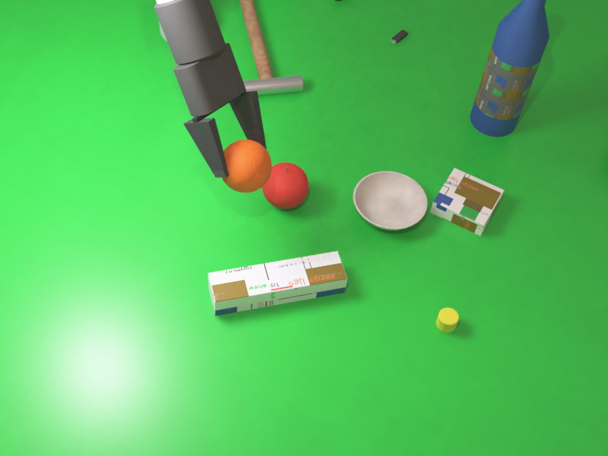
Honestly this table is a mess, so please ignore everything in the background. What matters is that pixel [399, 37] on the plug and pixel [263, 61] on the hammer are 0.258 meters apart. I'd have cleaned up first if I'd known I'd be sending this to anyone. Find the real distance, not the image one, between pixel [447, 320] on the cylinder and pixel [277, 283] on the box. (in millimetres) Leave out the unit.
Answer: 234
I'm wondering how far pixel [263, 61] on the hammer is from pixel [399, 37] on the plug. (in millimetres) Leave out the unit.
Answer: 258
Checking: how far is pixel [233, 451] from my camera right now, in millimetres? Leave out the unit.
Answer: 1074
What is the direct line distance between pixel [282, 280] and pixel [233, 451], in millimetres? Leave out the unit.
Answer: 240
